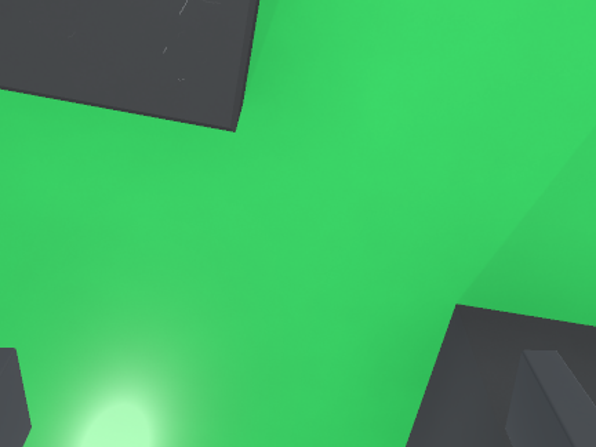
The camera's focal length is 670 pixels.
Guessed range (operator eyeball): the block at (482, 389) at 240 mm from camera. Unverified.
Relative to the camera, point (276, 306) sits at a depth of 226 mm.
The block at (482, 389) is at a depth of 190 mm.
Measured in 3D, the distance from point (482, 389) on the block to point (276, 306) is 72 mm.
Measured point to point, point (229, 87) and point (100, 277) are 91 mm apart.
